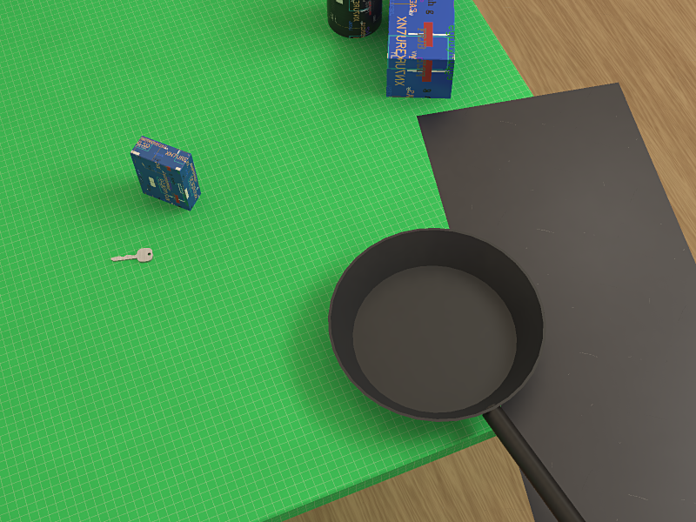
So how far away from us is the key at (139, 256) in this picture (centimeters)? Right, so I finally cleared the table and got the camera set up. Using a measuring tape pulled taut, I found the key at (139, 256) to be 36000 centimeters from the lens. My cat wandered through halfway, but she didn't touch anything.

I think there's been a mix-up: it looks like 124.7 centimeters, not 36000 centimeters.

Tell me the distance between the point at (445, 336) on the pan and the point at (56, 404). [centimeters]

Around 44.1 centimeters.

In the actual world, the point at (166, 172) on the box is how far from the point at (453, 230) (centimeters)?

Around 34.3 centimeters.

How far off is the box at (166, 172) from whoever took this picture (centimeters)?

Around 122.6 centimeters.

